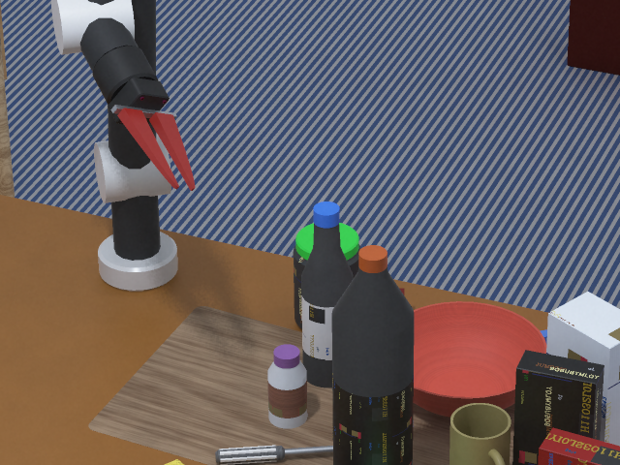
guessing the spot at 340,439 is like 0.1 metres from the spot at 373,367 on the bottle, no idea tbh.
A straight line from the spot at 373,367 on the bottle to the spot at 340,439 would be 0.12 metres long.
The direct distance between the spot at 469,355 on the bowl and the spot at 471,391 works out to 0.06 metres.
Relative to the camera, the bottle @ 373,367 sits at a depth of 2.74 metres.
